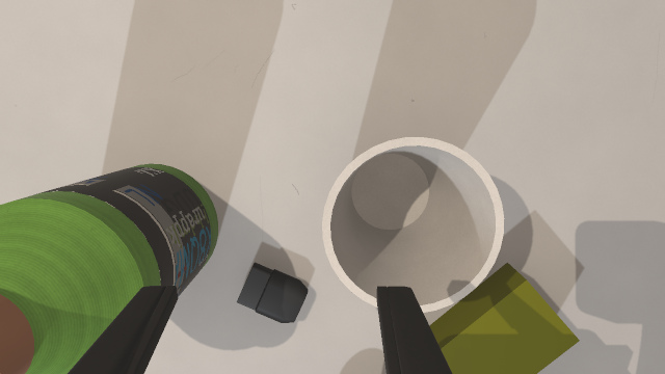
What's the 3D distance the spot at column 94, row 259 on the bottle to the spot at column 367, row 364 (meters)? 0.167m.
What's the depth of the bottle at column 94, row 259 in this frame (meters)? 0.144m.
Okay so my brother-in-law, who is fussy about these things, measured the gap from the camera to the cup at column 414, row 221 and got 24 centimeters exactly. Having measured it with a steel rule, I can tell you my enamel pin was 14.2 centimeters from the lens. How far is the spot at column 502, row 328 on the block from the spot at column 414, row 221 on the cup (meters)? 0.065m.
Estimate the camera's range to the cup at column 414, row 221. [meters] 0.24m.
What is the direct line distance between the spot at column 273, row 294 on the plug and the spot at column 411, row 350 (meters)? 0.154m.
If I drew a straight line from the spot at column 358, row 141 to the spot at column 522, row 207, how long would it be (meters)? 0.09m.
